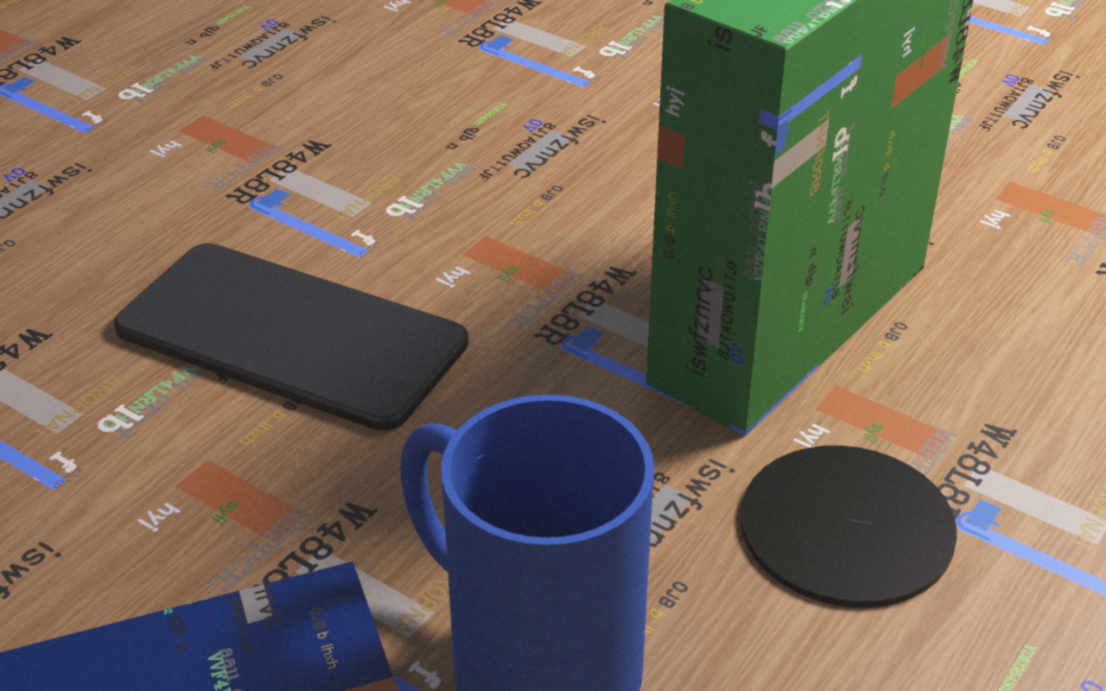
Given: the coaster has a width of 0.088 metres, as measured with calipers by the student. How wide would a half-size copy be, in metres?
0.044
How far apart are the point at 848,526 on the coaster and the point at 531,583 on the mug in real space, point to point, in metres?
0.188
